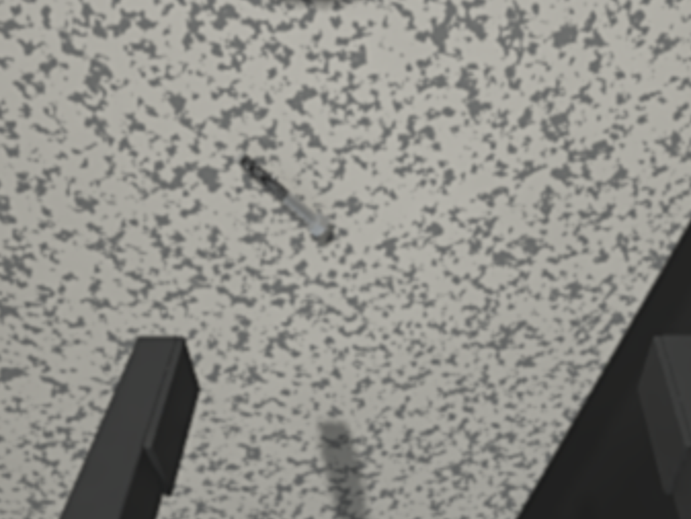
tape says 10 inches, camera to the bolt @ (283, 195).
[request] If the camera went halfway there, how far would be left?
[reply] Going by the figure you gave, it's 5 inches.
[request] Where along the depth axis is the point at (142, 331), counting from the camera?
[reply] Depth: 11.6 inches.
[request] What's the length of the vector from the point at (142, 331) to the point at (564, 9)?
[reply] Straight line: 7.4 inches.
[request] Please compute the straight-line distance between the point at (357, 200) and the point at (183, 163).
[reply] 2.3 inches
